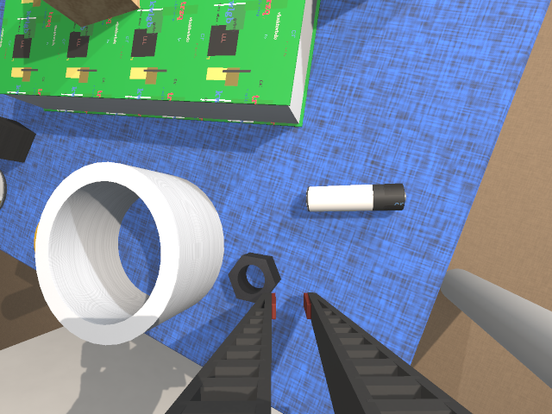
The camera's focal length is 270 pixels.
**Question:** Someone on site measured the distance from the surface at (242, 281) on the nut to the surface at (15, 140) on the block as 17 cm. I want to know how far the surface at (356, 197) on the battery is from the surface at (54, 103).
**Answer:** 17.8 cm

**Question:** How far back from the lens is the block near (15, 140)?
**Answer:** 16.9 cm

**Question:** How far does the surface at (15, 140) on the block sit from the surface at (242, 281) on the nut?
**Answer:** 17 cm

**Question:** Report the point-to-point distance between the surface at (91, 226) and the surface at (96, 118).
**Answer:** 6.9 cm

